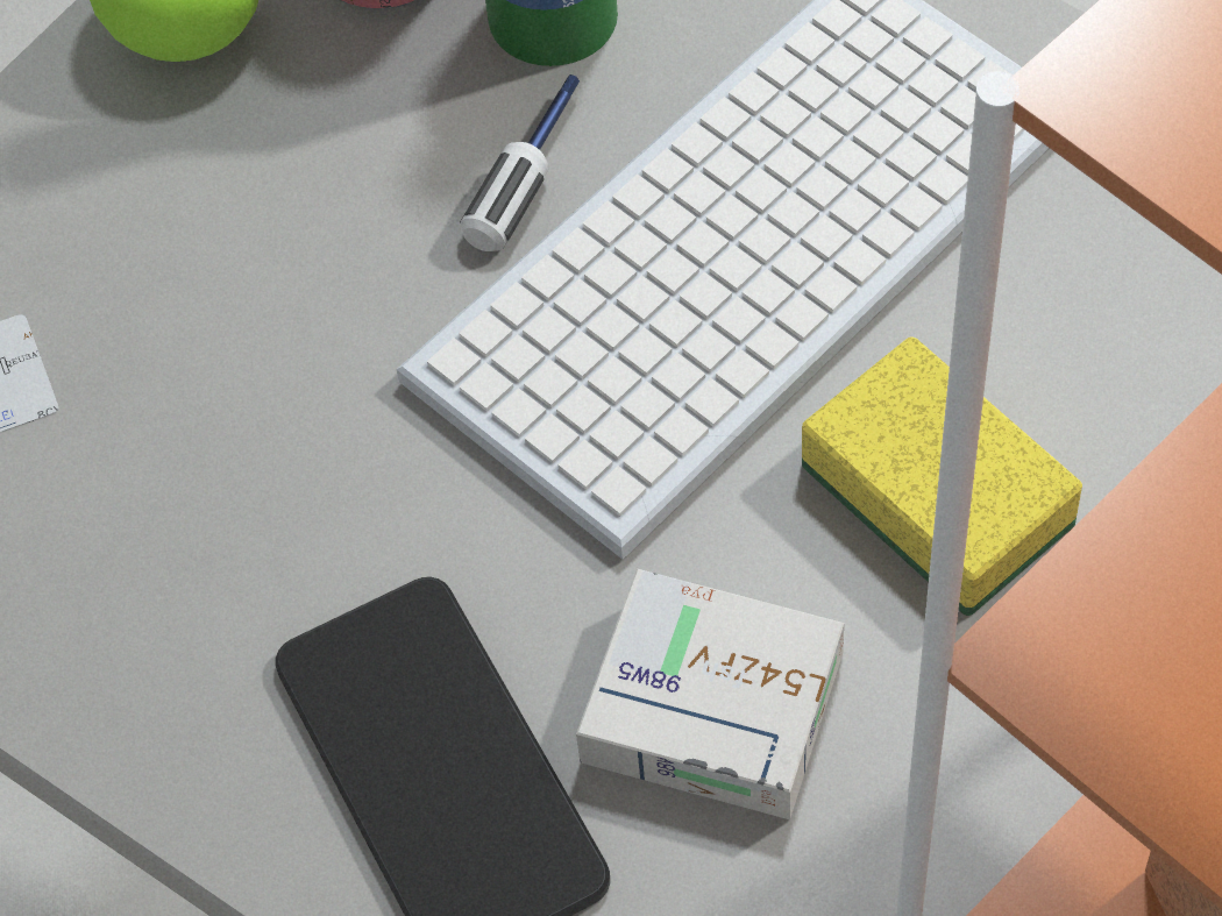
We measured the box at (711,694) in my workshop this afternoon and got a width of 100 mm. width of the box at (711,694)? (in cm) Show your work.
True size = 10.0 cm (from the question)
There's nothing to calculate: the width is 10.0 cm.
